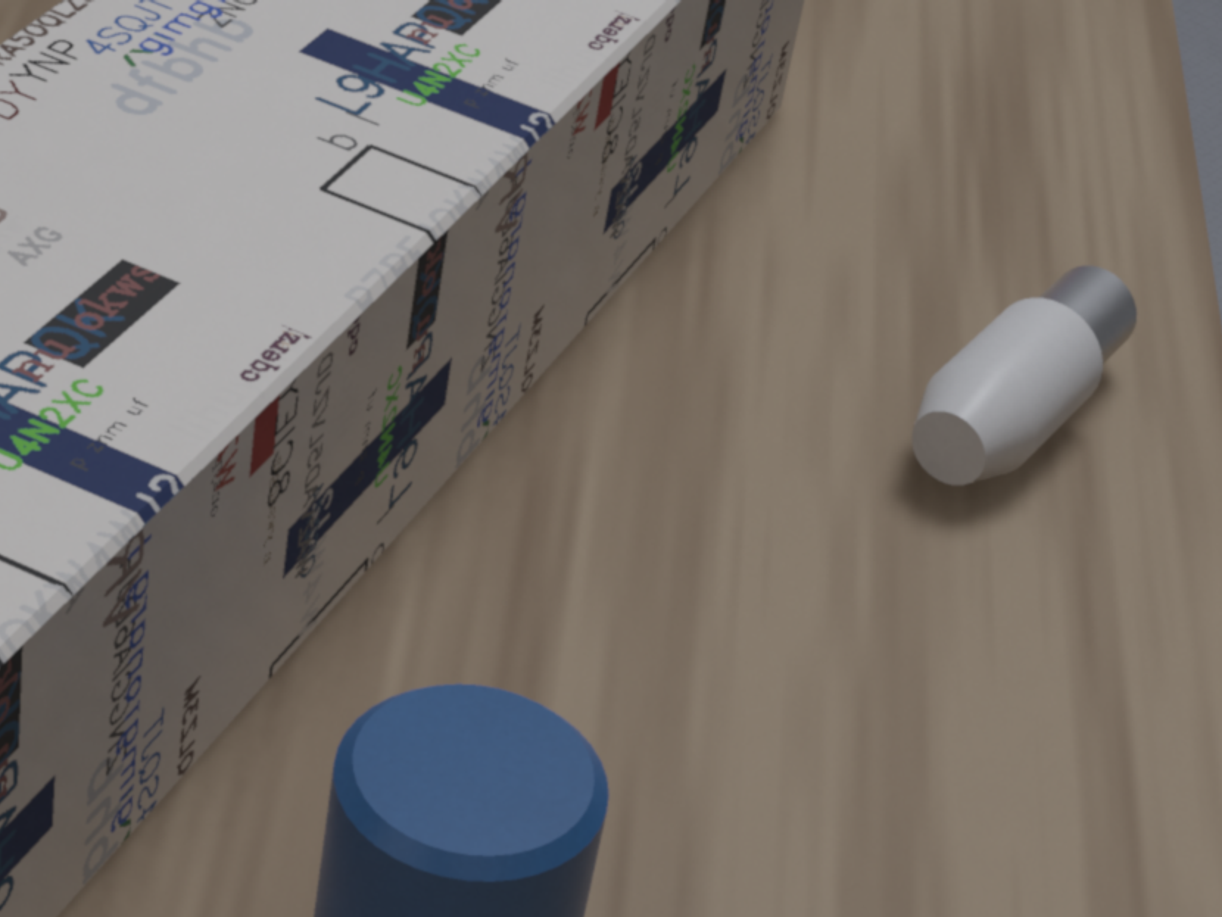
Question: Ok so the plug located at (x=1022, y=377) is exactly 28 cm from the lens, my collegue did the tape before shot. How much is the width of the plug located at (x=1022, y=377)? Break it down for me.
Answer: Depth ≈ 28.0 cm (given)
Endpoints: (981, 332), (1066, 418)
Size in the image = √((1066 − 981)² + (418 − 332)²) = 121 px
Focal length ≈ 2920 px
True size = depth × size in the image / focal length = 28.0 × 121 / 2920 = 1.2 cm
